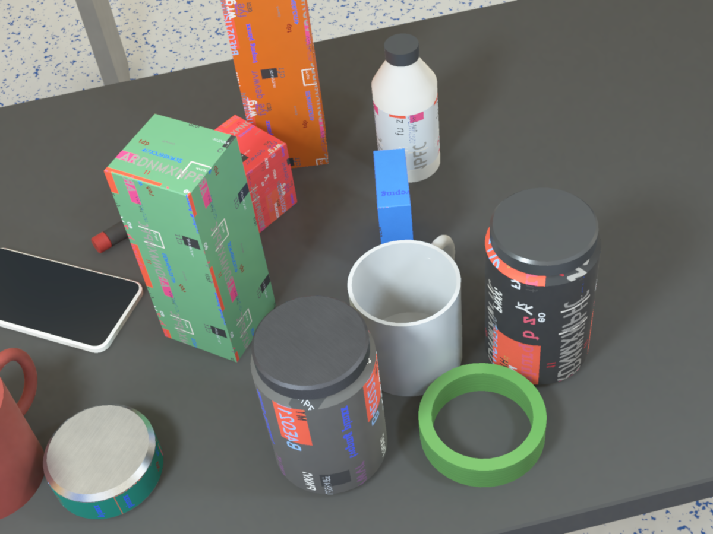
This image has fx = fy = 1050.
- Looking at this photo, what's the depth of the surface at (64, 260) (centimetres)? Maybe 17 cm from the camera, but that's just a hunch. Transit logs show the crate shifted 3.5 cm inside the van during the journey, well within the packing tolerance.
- about 96.5 cm
